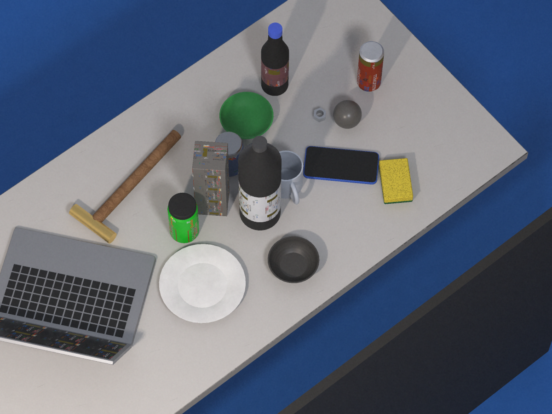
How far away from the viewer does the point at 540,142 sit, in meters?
5.05 m.
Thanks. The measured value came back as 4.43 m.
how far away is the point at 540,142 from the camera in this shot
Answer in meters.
4.43 m.
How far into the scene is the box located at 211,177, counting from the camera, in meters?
3.46 m.
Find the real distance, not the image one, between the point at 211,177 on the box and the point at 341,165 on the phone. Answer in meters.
0.3 m.
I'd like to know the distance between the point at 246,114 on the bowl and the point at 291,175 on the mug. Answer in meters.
0.16 m.
